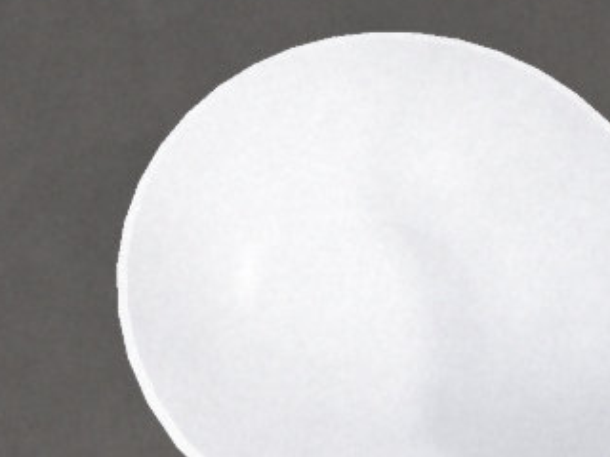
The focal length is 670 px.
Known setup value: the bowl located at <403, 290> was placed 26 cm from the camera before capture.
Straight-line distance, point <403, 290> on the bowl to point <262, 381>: 6.6 cm.
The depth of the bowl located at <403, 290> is 26 cm.
